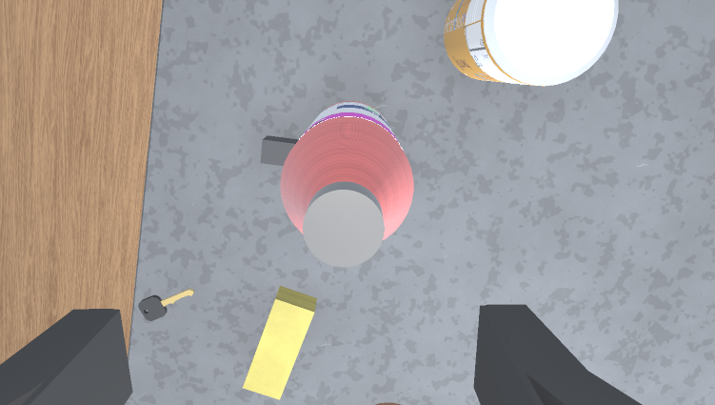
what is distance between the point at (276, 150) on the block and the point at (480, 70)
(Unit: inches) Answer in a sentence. The segment joining the point at (276, 150) on the block and the point at (480, 70) has a length of 6 inches.
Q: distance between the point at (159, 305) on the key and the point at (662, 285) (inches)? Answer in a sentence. In the real scene, the point at (159, 305) on the key and the point at (662, 285) are separated by 16.9 inches, point to point.
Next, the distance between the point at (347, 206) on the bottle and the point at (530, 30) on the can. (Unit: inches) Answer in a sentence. Taking depth into account, the point at (347, 206) on the bottle and the point at (530, 30) on the can are 5.5 inches apart.
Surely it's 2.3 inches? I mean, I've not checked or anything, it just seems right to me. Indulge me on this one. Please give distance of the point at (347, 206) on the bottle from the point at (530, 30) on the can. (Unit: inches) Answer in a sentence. Measured point to point, the point at (347, 206) on the bottle and the point at (530, 30) on the can are 5.5 inches apart.
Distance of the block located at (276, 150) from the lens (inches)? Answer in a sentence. Along the camera's viewing axis, the block located at (276, 150) is 13.9 inches out.
